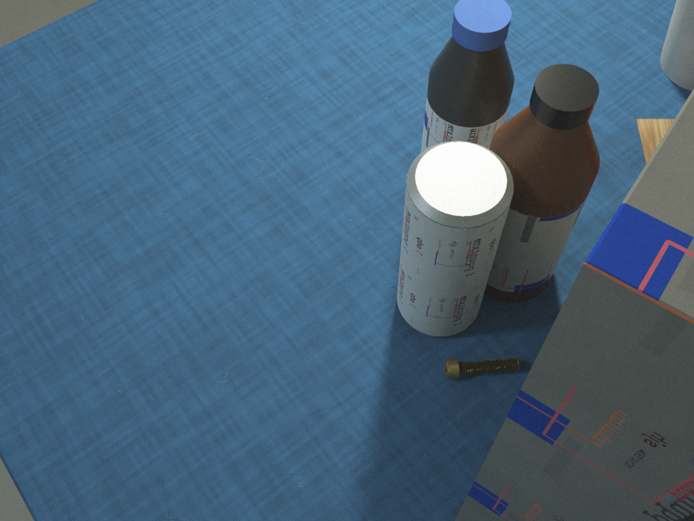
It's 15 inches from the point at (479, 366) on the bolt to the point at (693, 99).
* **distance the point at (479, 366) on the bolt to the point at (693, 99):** 15 inches
